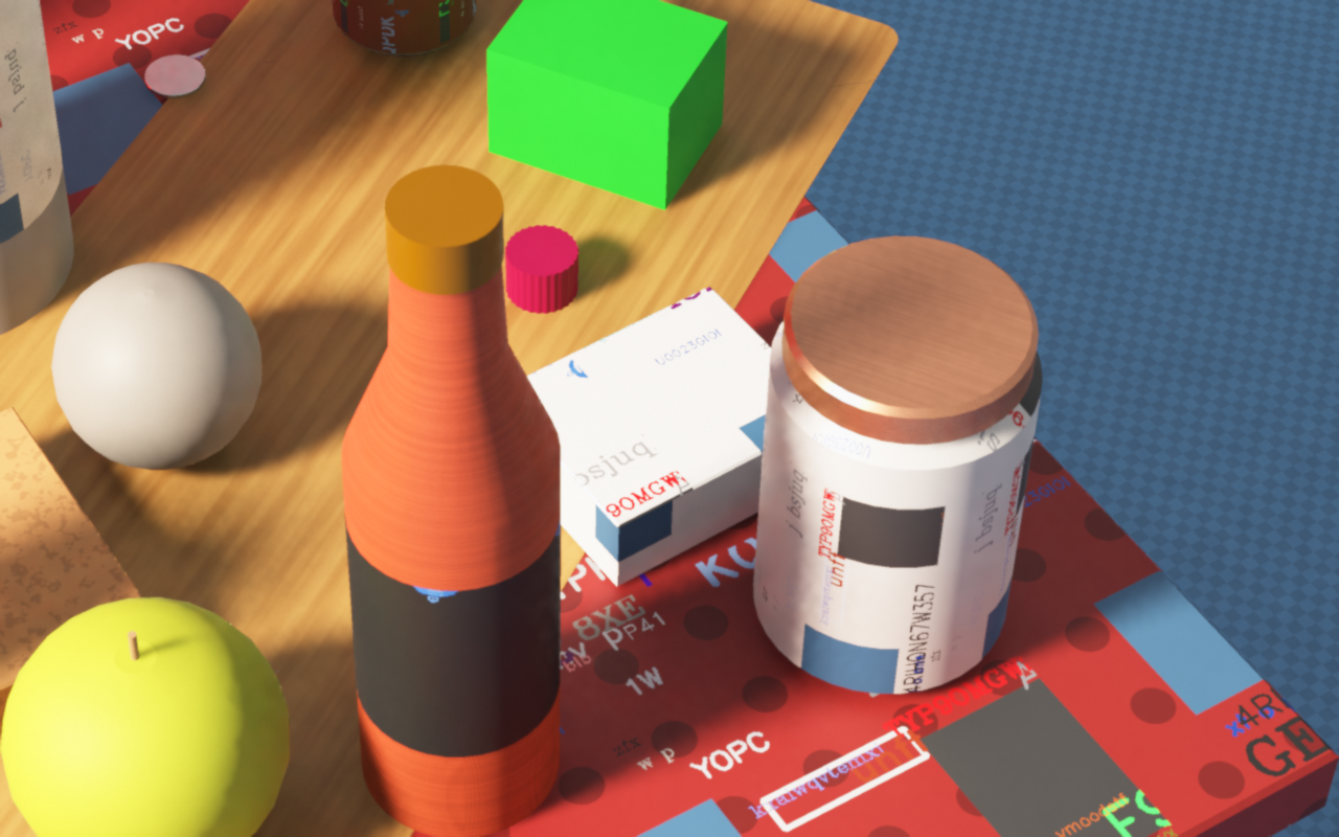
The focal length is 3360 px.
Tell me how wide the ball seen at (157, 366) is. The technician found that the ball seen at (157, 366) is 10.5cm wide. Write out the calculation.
Real size = 10.5 cm (from the question)
Answer: 10.5 cm
